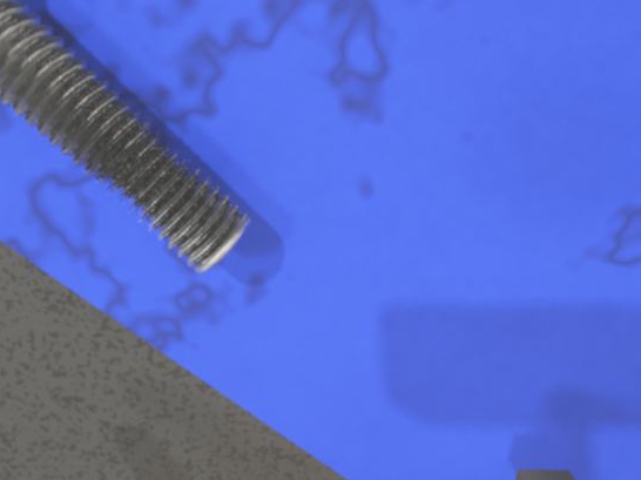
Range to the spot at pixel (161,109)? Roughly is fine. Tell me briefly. Somewhere near 4 inches.
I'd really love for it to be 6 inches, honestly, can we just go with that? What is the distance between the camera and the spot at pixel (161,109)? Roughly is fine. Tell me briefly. Somewhere near 4 inches.
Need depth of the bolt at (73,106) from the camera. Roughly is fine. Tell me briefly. About 3 inches from the camera.
